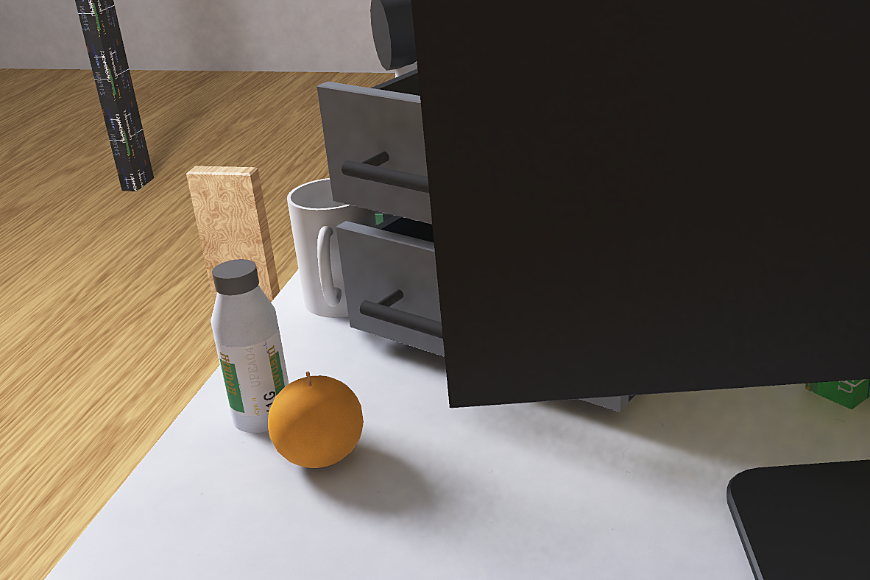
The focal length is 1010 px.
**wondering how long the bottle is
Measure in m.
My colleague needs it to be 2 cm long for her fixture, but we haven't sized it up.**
0.129 metres

